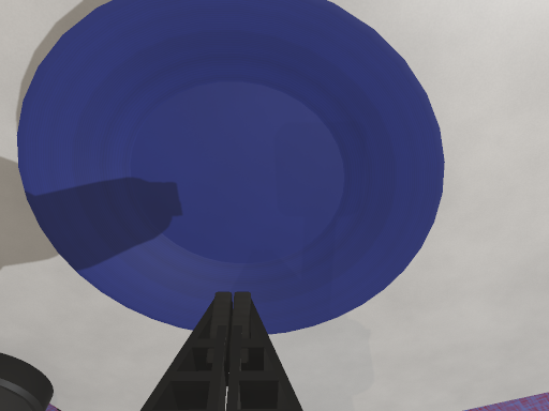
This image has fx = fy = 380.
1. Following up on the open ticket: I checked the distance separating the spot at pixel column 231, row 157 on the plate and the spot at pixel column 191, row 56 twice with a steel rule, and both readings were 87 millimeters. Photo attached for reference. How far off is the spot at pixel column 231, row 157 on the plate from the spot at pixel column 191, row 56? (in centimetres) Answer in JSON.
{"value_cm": 8.7}
